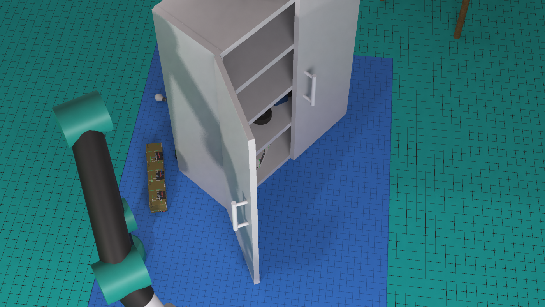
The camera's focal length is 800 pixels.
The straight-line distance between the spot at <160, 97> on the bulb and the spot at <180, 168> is 0.26 metres.
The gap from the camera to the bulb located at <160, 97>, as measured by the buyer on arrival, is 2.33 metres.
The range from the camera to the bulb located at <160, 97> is 2.33 metres.
